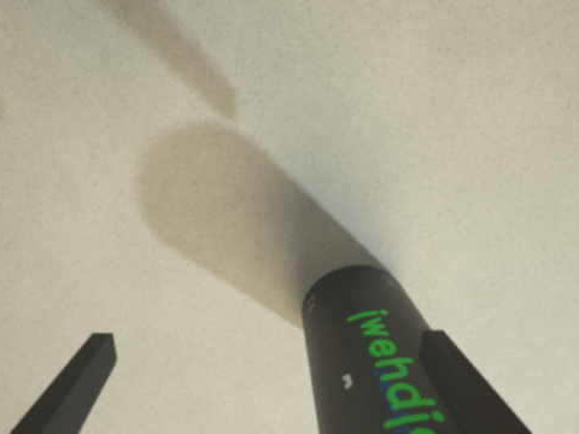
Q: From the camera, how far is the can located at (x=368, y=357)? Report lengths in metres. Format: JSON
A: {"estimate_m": 0.142}
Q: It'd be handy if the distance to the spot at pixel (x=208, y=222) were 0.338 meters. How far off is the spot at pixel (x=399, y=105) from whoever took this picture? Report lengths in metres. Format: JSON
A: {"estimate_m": 0.185}
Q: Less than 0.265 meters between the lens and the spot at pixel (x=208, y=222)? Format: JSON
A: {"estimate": true}
